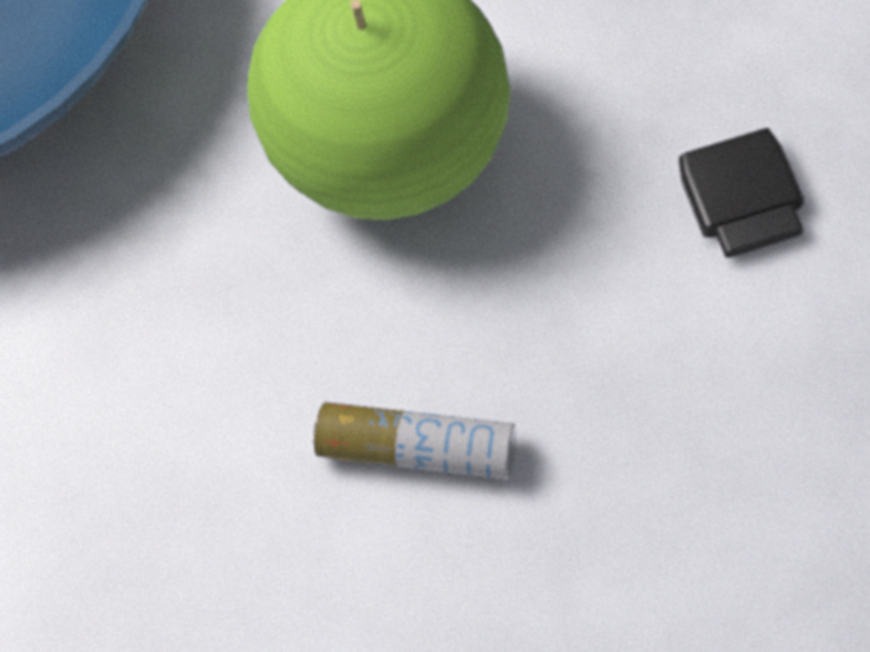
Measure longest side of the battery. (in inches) 2 inches.
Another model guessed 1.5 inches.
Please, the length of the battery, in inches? 2 inches.
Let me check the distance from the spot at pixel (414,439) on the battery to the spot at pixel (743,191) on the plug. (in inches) 4.4 inches.
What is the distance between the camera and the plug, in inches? 19.6 inches.
